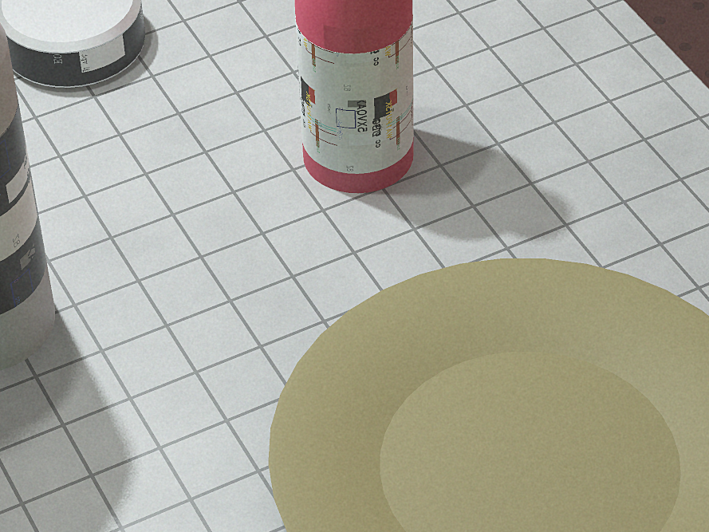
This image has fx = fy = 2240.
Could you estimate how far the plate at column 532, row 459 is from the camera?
Approx. 110.2 centimetres
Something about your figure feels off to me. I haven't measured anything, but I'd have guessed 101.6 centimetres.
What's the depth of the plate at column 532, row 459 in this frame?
Approx. 110.2 centimetres
